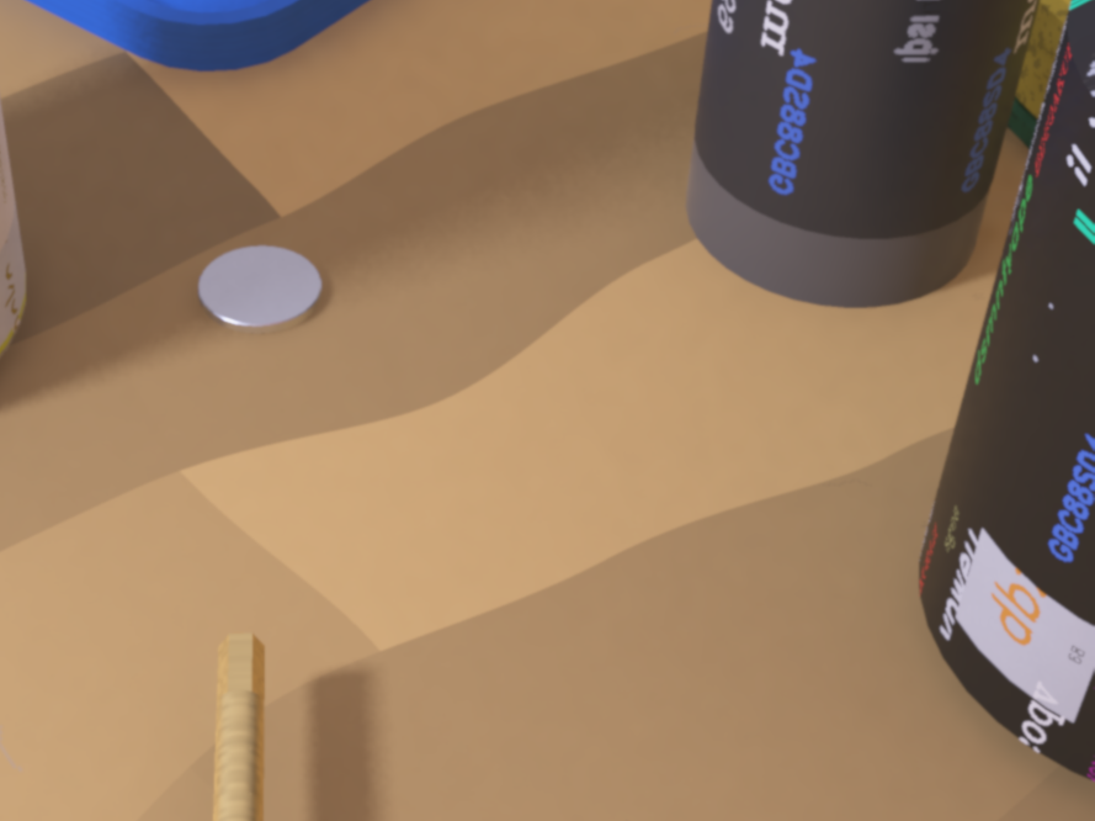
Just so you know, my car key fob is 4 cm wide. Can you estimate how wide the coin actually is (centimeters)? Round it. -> 2 cm
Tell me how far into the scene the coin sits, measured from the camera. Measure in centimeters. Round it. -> 34 cm
